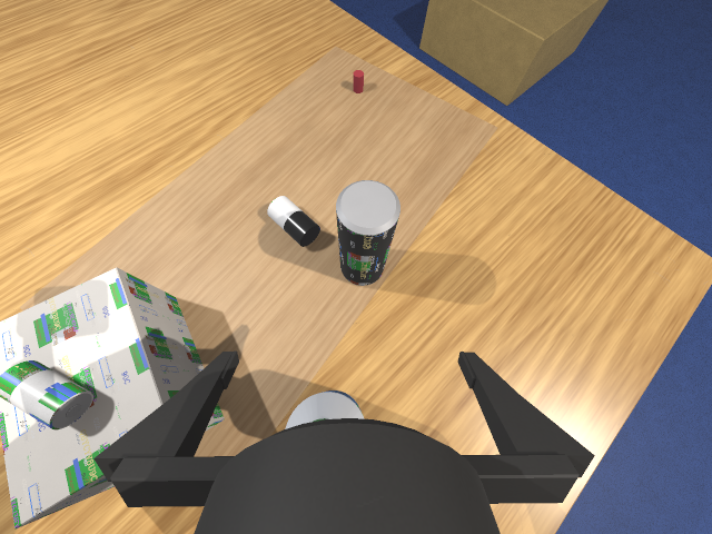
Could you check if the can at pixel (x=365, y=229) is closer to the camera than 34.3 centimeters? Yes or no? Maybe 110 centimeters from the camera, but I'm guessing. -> yes
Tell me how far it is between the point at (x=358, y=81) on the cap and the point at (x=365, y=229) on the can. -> about 34.5 centimeters
